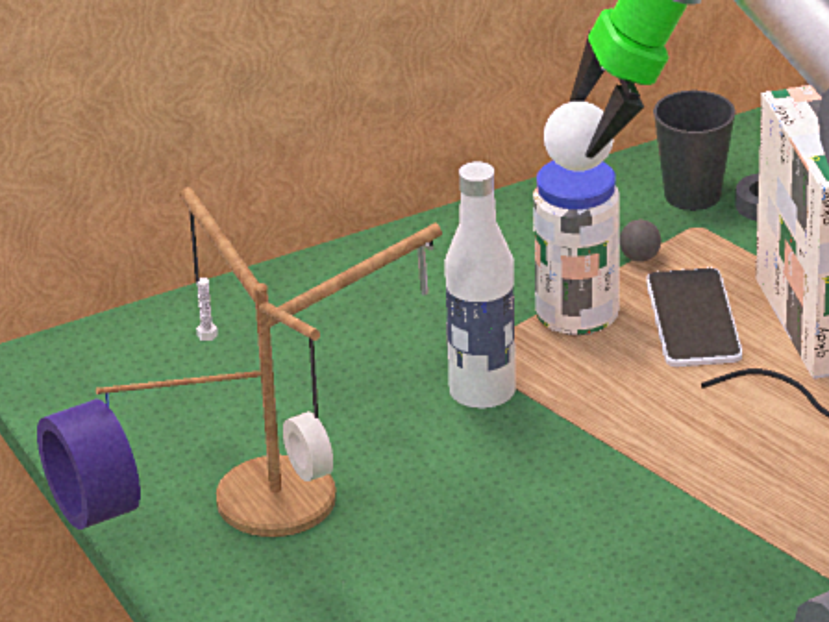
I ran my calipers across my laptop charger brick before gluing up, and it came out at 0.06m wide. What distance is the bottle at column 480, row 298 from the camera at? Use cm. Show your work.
Actual size ~ 5.8 cm
Opposite edges: (446, 285), (512, 284)
Apparent size = sqrt((512 - 446)**2 + (285 - 284)**2) = 66 px
Focal length ~ 3380 px
Distance from the camera = focal length * actual size / apparent size = 3380 * 5.8 / 66 = 297.0 cm
